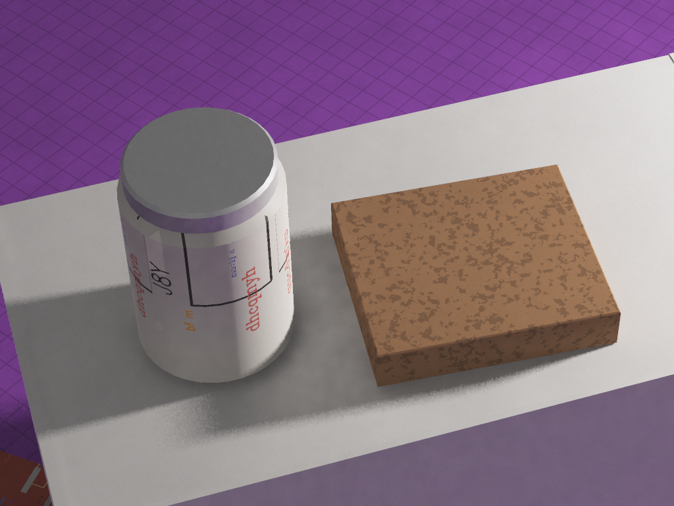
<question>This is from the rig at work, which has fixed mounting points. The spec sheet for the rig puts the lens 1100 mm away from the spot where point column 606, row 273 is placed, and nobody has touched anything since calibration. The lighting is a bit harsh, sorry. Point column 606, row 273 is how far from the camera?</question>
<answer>The camera is 1100 mm from point column 606, row 273.</answer>
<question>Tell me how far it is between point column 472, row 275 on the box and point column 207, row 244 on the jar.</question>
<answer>Straight line: 180 mm.</answer>
